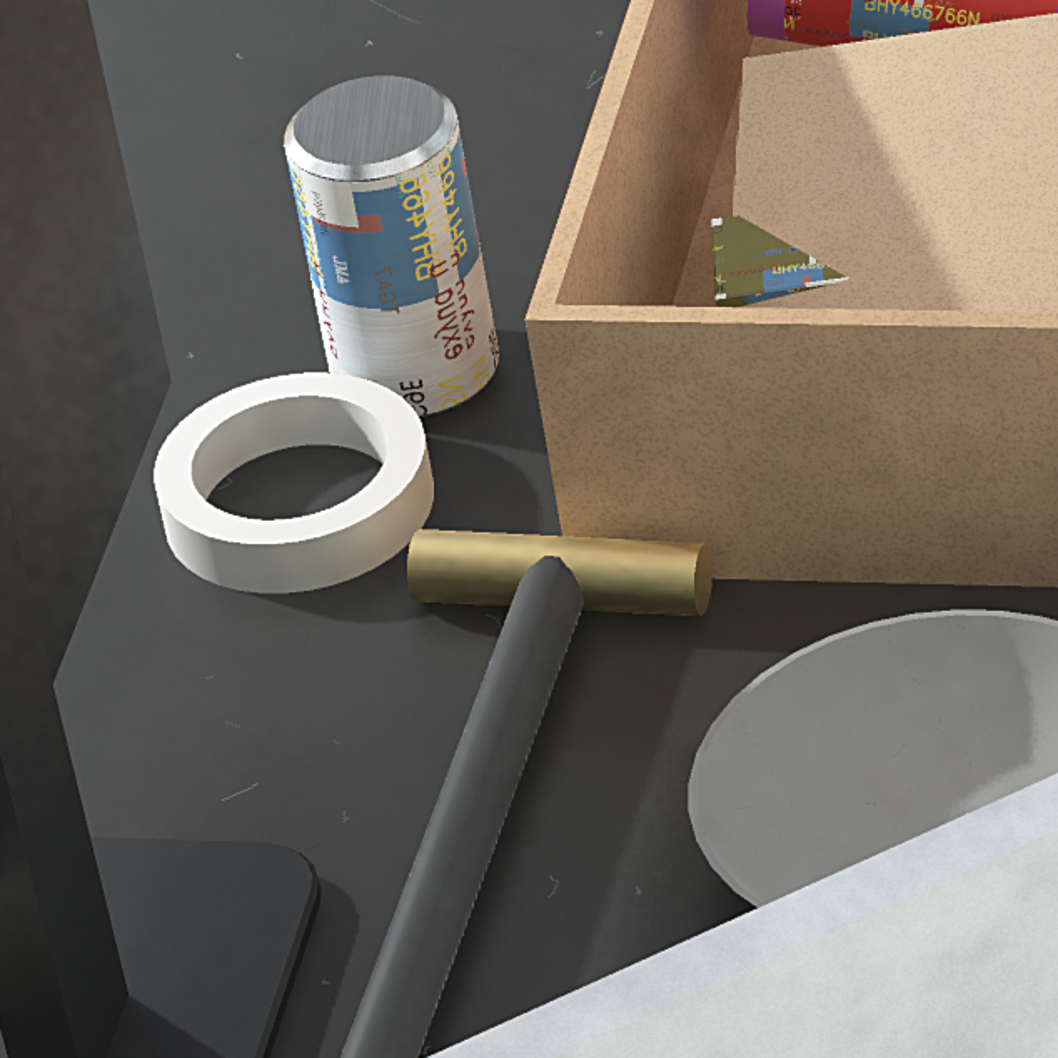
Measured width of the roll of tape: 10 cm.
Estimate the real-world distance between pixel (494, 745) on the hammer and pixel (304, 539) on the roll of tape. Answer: ~15 cm
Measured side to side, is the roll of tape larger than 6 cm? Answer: yes
